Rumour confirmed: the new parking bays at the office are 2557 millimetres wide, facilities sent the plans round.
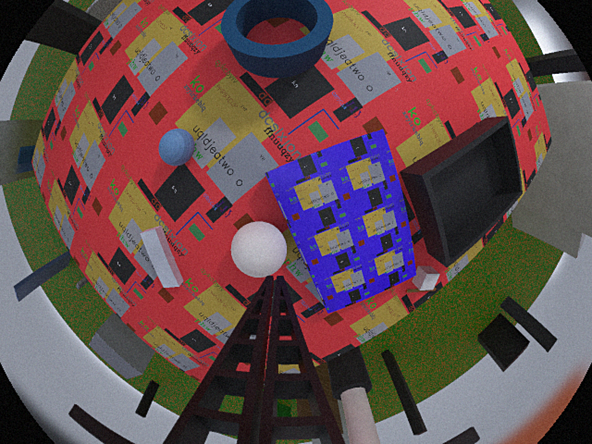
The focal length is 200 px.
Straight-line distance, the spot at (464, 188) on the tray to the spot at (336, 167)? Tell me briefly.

About 202 millimetres, straight-line.

